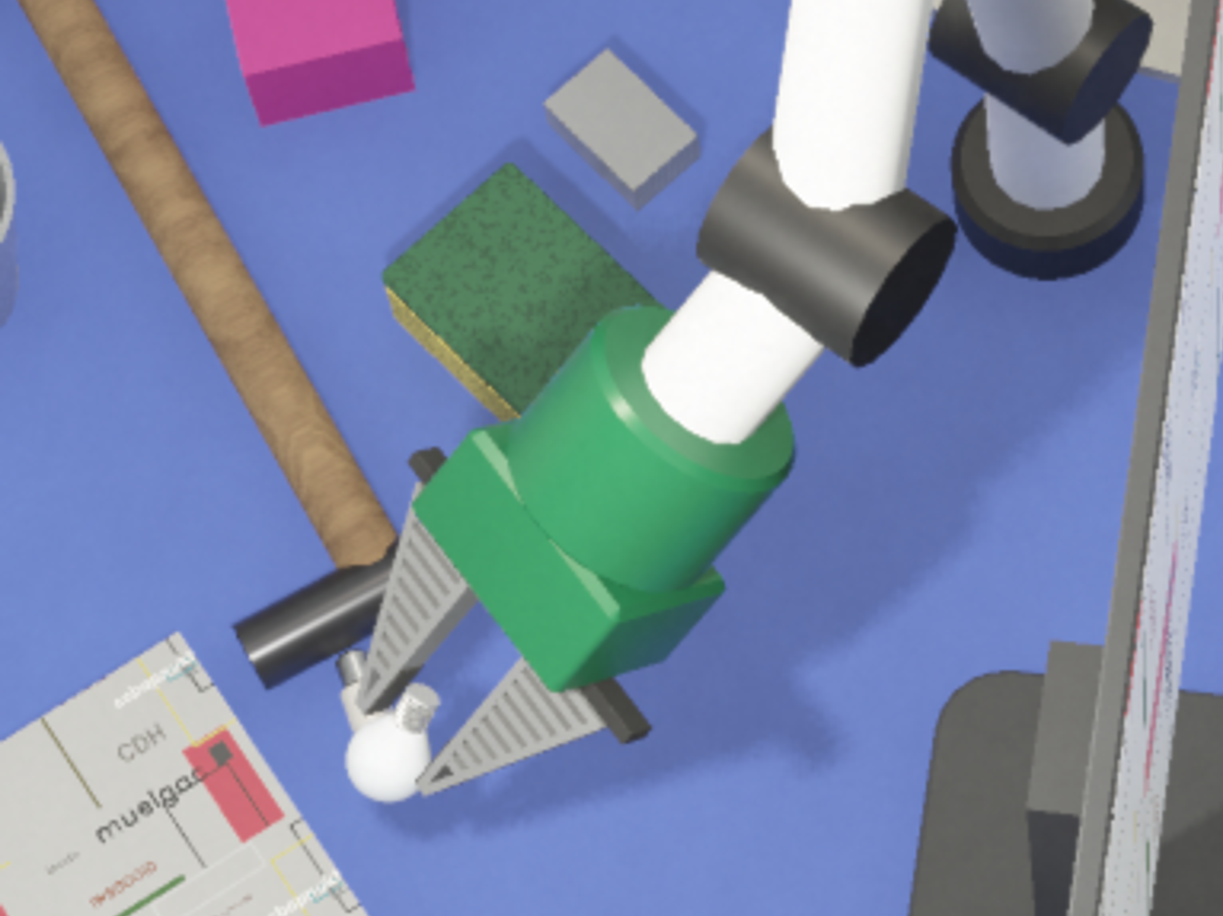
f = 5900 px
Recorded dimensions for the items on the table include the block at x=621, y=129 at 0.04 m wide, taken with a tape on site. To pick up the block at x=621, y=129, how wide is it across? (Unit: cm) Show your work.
Actual size ≈ 4.0 cm (your figure)
No estimate is needed, so the answer is 4.0 cm.
